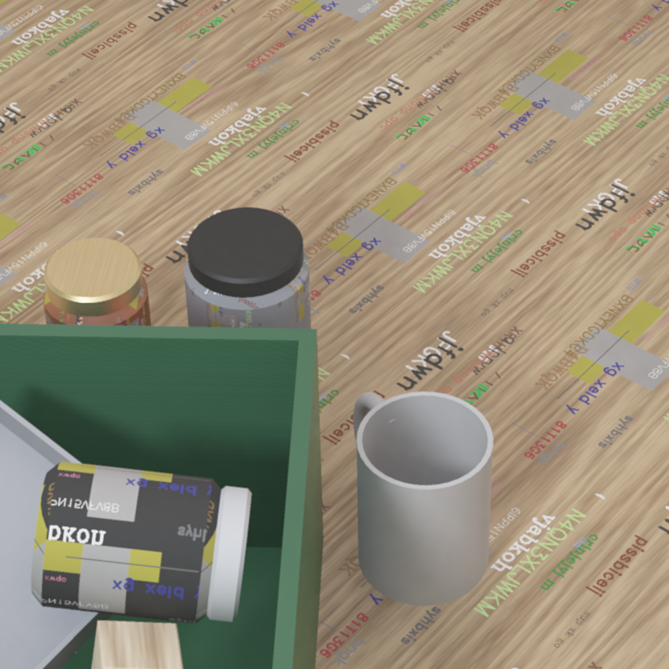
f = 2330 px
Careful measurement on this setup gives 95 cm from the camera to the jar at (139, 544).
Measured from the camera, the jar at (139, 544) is 95 cm away.
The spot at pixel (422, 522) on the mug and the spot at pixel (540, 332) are 21.2 cm apart.
